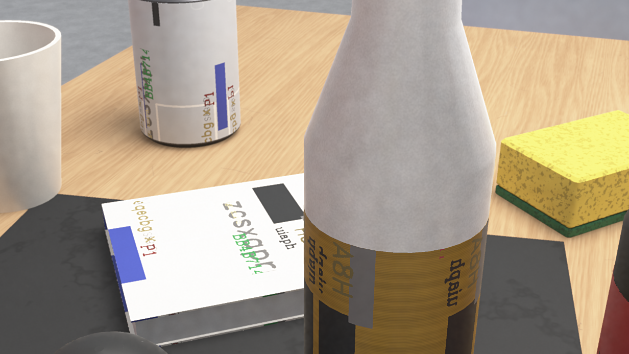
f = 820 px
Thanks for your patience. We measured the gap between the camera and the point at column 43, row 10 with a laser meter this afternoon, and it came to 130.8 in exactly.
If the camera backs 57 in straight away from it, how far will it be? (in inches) 187.8
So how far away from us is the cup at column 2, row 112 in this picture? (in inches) 17.7
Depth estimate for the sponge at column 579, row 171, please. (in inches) 17.8
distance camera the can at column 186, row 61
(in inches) 21.1
